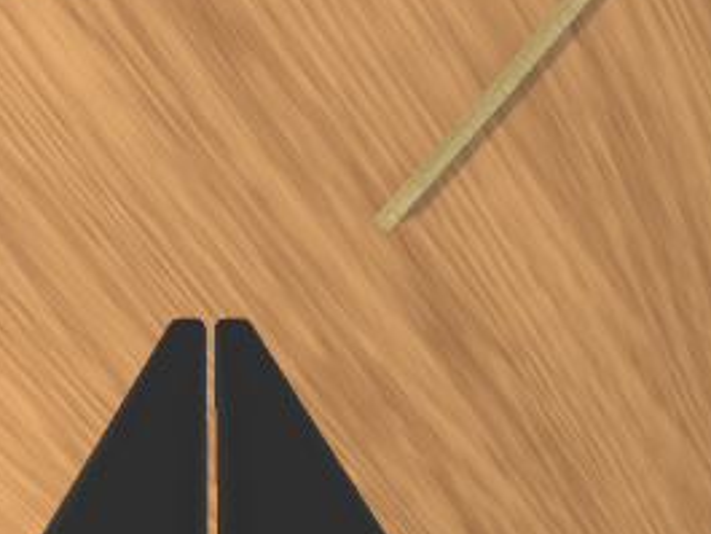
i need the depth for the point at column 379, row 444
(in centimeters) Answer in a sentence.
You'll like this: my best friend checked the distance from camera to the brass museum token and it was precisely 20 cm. The distance from the camera to the point at column 379, row 444 is 20.7 cm.
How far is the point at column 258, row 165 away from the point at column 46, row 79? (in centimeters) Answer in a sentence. A straight line from the point at column 258, row 165 to the point at column 46, row 79 would be 4.2 cm long.
